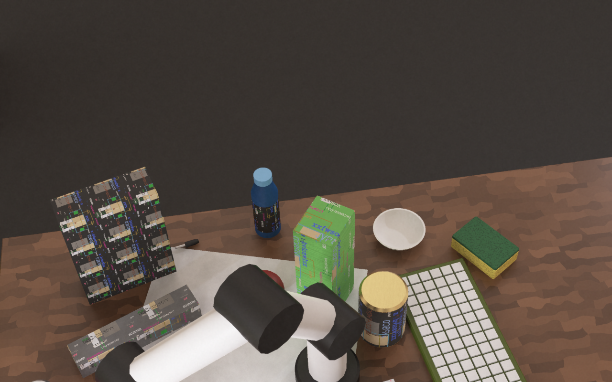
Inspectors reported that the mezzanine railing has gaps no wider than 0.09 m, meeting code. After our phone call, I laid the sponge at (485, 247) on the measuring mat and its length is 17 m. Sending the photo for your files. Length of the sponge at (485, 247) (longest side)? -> 17 m can't be right. It looks like about 0.1 m.
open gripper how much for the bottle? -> 0.04 m
